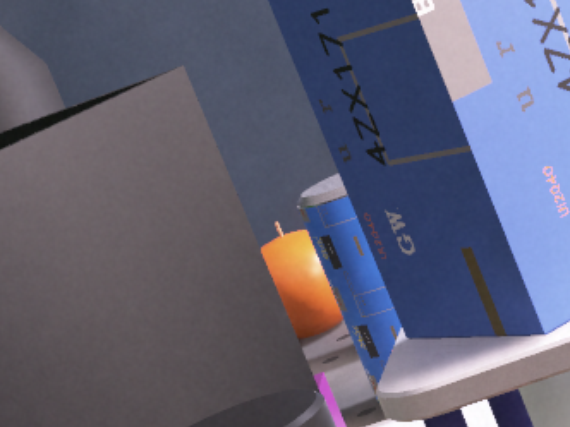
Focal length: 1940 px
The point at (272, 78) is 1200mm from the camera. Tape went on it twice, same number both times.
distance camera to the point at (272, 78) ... 1200mm
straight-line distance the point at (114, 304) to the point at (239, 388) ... 58mm
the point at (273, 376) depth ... 665mm
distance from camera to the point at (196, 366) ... 642mm
